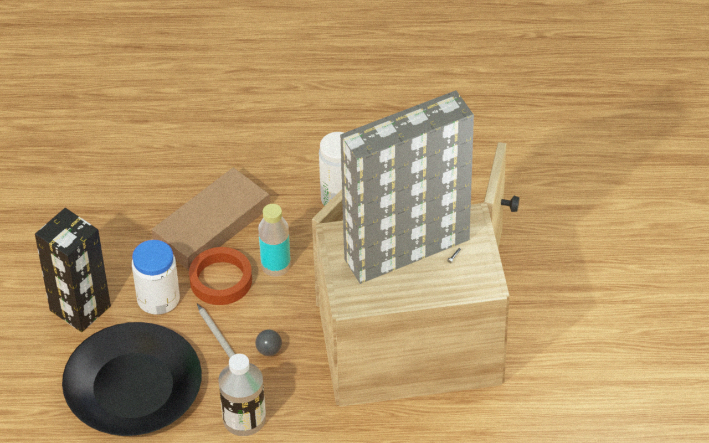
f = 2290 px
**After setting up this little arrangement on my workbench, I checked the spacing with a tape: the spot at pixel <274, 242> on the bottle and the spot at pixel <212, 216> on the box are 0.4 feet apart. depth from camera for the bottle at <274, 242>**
9.5 feet.

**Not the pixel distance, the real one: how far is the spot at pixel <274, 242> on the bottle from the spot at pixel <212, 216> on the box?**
0.4 feet.

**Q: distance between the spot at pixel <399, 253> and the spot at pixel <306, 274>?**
0.9 feet.

